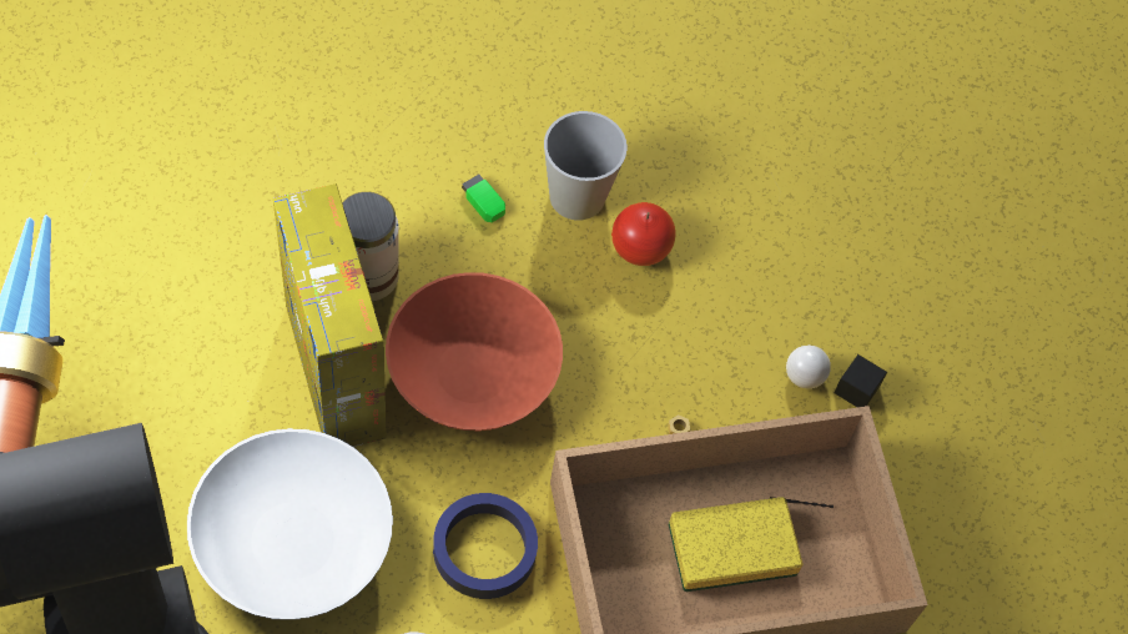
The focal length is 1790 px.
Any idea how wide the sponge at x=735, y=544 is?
Probably around 0.08 m.
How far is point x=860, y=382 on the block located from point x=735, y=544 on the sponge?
~0.21 m
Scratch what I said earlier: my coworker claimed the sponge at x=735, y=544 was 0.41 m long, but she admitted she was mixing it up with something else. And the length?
I'd put the sponge at x=735, y=544 at 0.11 m.
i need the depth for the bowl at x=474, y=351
Its depth is about 1.79 m.
